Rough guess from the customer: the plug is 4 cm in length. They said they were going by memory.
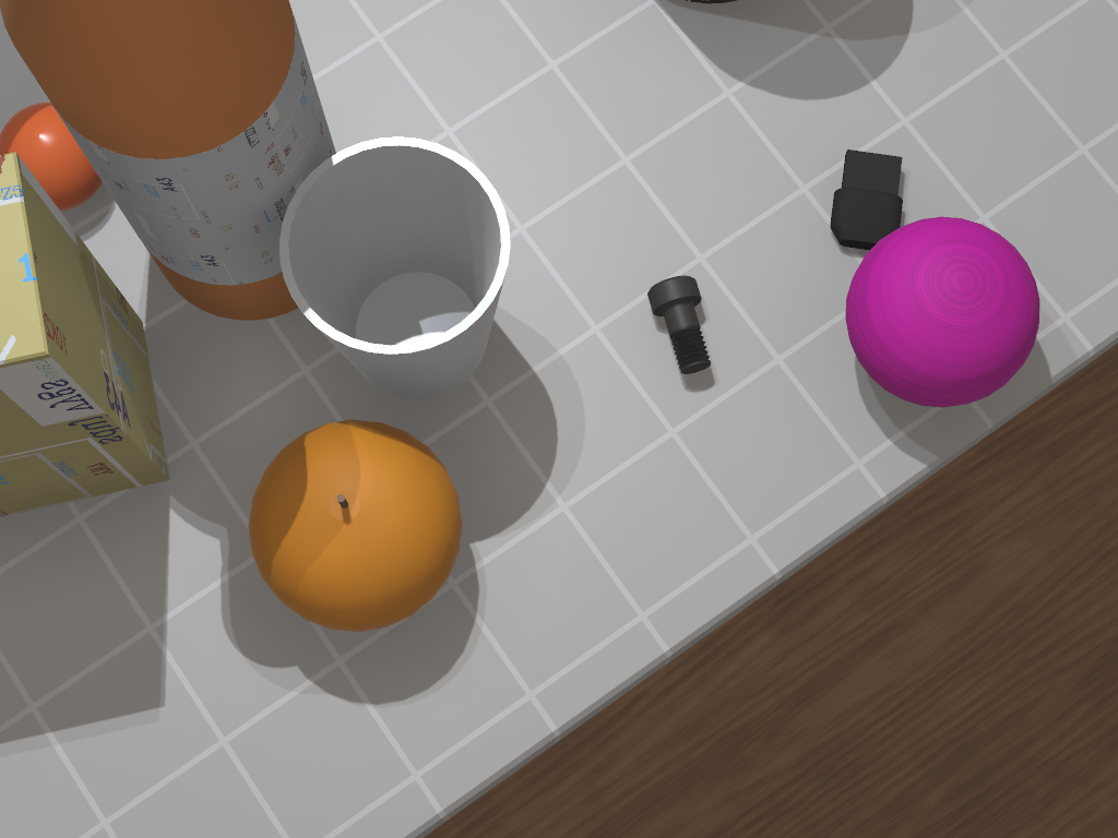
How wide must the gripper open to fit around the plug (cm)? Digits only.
2.5

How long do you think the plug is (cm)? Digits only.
3.8

